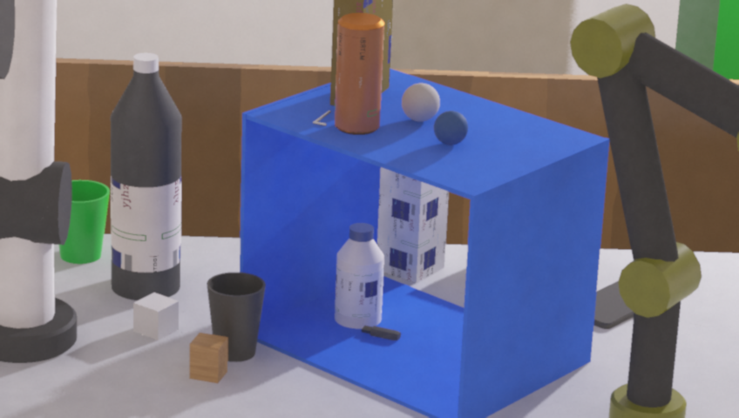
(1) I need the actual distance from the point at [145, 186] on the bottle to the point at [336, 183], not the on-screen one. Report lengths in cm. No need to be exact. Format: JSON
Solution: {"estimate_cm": 24}
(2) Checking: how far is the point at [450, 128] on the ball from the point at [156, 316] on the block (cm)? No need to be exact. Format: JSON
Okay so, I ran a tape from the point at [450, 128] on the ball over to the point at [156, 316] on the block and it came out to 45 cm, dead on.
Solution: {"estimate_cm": 45}
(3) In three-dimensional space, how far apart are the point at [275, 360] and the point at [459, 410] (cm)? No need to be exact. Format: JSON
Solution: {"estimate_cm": 27}
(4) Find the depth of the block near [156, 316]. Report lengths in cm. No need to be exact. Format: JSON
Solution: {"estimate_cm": 280}
